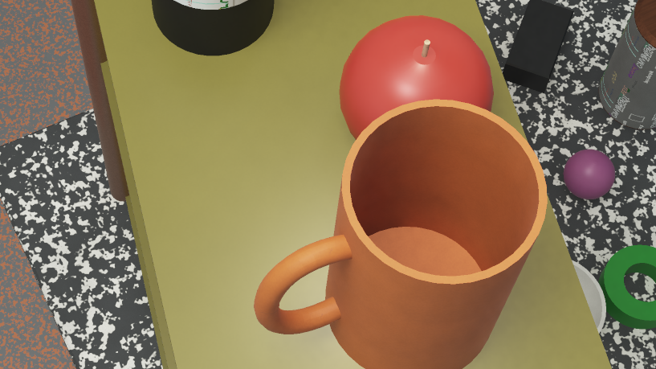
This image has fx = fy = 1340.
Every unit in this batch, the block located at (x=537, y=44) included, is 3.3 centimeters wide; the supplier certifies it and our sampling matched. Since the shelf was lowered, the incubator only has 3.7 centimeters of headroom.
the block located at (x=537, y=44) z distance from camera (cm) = 99.6
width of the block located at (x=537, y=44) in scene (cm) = 3.3
